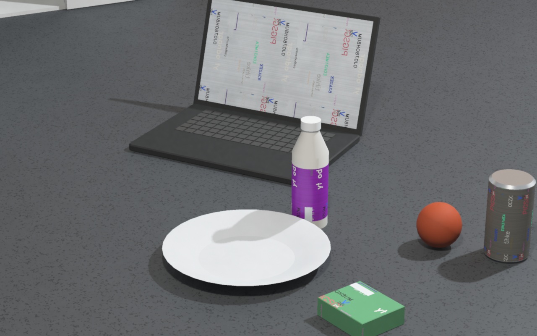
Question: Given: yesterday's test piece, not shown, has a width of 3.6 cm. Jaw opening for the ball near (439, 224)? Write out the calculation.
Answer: Depth ≈ 188.6 cm
Edges: (423, 208), (455, 240)
Size in the image = sqrt((455 - 423)^2 + (240 - 208)^2) = 45 px
Focal length ≈ 1300 px
True size = depth * size in the image / focal length = 188.6 * 45 / 1300 = 6.5 cm
